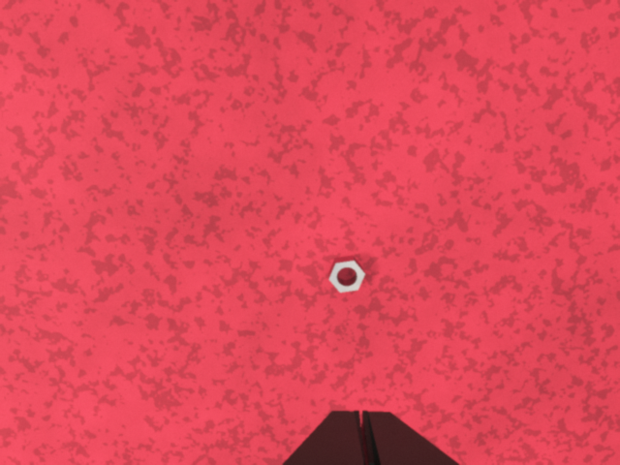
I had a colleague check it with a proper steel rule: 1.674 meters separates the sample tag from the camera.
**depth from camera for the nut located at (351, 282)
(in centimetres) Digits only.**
27.5

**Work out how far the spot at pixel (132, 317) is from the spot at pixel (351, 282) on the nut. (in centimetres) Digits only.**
11.8

